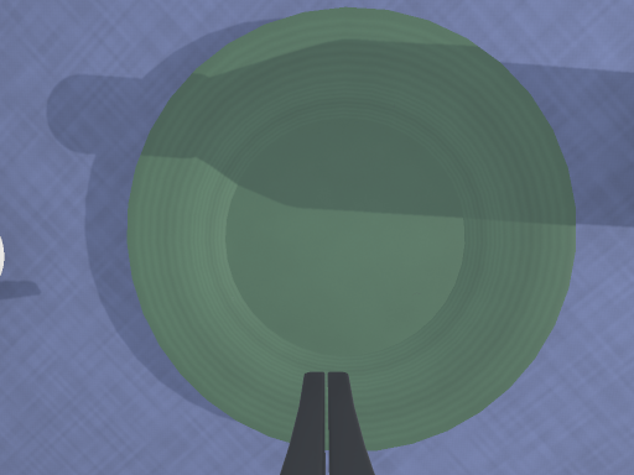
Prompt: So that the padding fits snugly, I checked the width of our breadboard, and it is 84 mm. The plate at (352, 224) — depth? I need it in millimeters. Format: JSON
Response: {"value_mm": 173}

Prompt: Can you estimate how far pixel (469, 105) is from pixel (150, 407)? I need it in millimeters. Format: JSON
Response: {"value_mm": 206}

